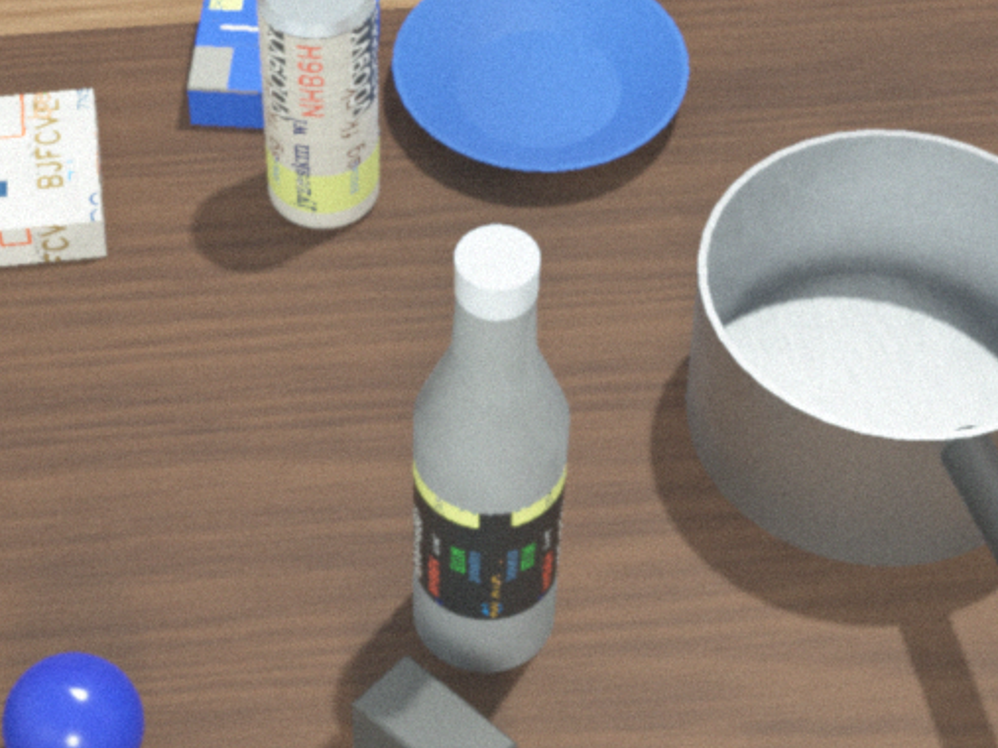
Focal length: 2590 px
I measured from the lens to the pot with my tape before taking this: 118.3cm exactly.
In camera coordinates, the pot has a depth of 118.3cm.
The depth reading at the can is 115.4cm.
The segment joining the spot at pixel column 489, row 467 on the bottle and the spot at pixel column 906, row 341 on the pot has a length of 29.6cm.
